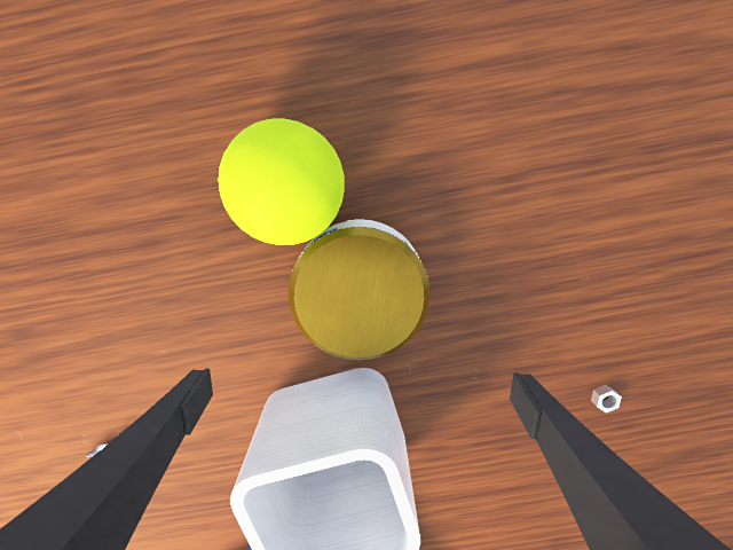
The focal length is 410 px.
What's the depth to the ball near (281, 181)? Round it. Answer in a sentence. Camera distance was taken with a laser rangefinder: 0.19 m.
The depth is 0.19 m.
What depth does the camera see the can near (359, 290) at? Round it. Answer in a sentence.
The camera is 0.24 m from the can near (359, 290).
